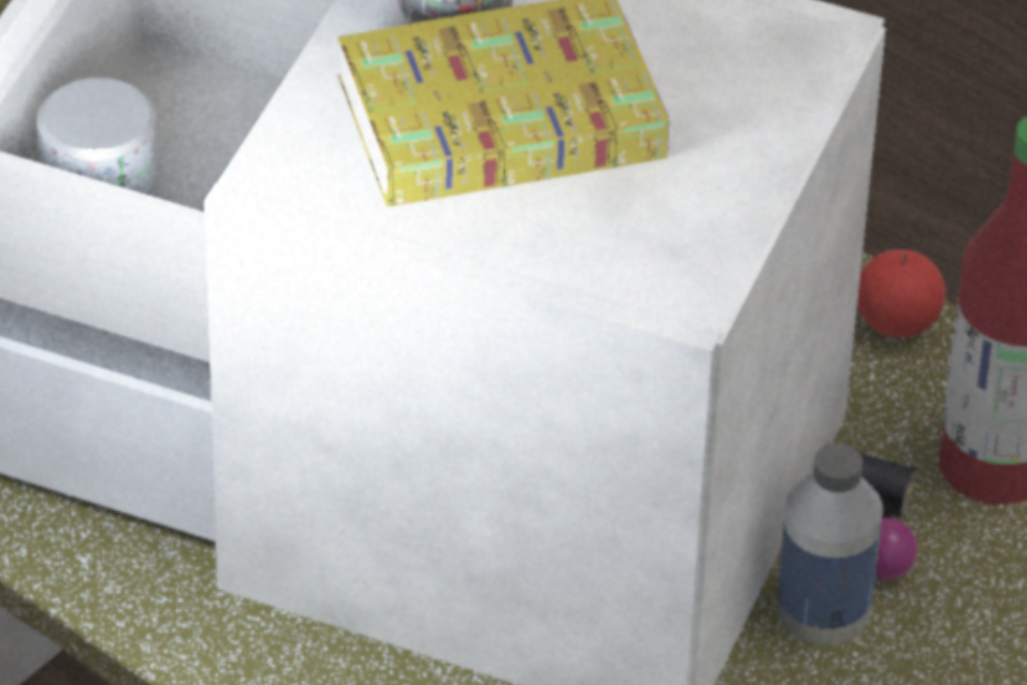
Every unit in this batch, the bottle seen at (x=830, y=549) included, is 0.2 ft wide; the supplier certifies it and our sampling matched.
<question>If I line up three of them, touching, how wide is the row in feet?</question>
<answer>0.6</answer>
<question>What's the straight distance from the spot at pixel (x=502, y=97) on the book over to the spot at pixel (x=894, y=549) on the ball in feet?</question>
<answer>1.5</answer>
